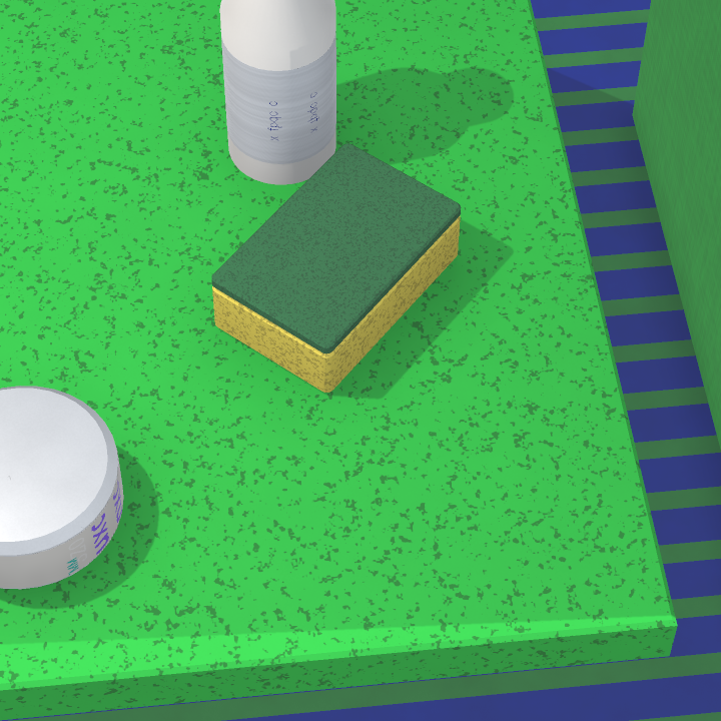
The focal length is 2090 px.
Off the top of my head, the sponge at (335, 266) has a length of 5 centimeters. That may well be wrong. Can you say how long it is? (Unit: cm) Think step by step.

Depth ≈ 94.8 cm
Edge pixels: (256, 350), (414, 179)
Apparent span = √((414 − 256)² + (350 − 179)²) = 233 px
Physical span = depth × apparent span / focal length = 94.8 × 233 / 2090 = 10.6 cm
